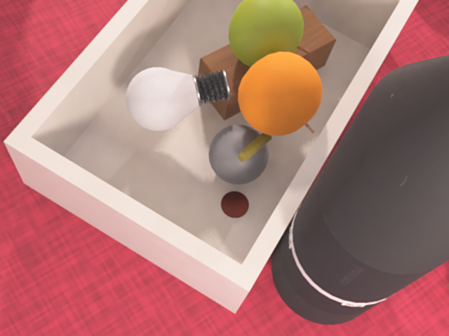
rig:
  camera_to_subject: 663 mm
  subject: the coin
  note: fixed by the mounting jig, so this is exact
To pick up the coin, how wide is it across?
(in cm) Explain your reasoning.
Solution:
Depth = 66.3 cm (from the question)
Edges: (220, 204), (248, 204)
Size in pixels = 248 − 220 = 28 px
Focal length ≈ 610 px
True size = depth × size in pixels ÷ focal length = 66.3 × 28 ÷ 610 = 3.0 cm
